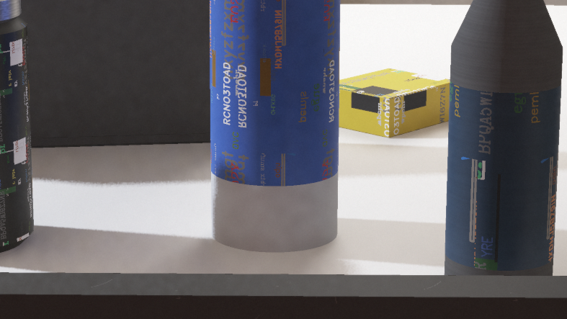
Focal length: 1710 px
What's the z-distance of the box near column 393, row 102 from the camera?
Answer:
124.9 centimetres.
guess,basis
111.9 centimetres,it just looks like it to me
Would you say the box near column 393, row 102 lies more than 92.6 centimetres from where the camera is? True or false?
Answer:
True.
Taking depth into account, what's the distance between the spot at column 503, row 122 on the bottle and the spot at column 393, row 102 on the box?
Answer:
35.7 centimetres.
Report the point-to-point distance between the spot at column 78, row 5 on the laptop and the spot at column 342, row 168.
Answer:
21.4 centimetres.
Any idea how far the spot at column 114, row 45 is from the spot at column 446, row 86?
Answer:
26.3 centimetres.
